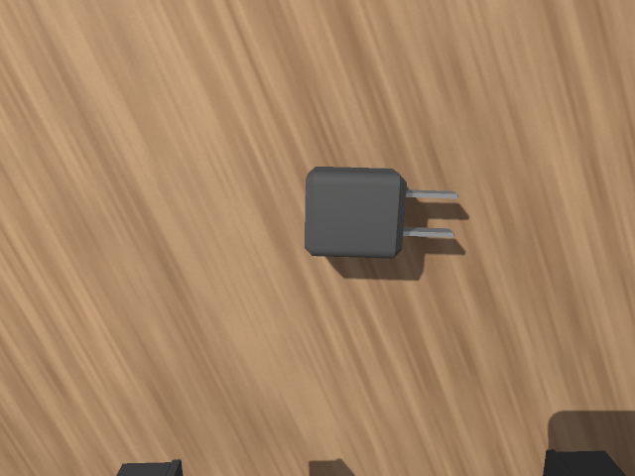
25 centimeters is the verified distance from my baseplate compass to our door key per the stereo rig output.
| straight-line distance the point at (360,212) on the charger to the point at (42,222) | 12 centimeters |
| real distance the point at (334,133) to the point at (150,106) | 6 centimeters |
